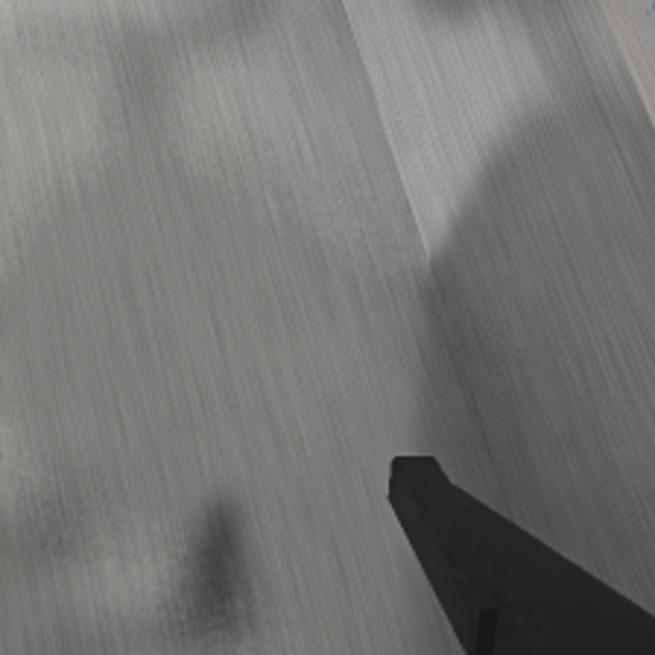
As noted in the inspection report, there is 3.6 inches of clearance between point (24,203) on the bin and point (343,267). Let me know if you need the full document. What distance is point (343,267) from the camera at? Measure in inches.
approximately 9.7 inches
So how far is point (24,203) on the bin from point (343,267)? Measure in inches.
3.6 inches
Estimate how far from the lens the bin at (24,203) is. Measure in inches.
approximately 8.7 inches
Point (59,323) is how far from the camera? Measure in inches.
approximately 8.5 inches
